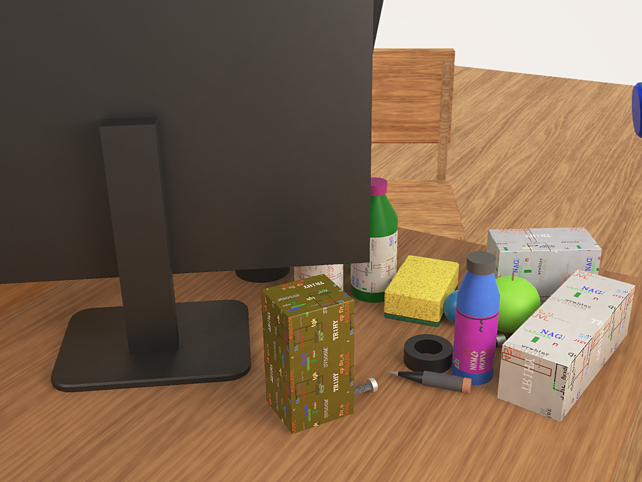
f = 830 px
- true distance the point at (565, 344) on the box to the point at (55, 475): 20.4 inches.
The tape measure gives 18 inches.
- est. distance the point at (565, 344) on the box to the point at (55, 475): 18 inches.
